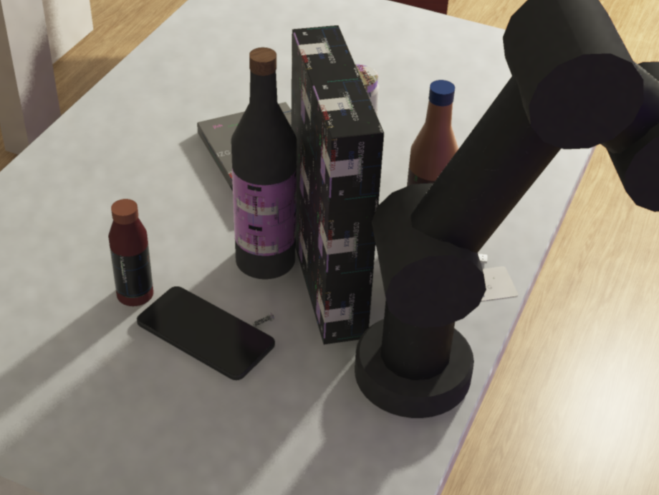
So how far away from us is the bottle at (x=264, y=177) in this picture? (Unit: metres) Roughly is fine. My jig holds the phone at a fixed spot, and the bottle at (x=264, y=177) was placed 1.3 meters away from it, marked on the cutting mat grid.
1.3 meters

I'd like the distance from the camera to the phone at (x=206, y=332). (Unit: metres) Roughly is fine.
1.33 meters

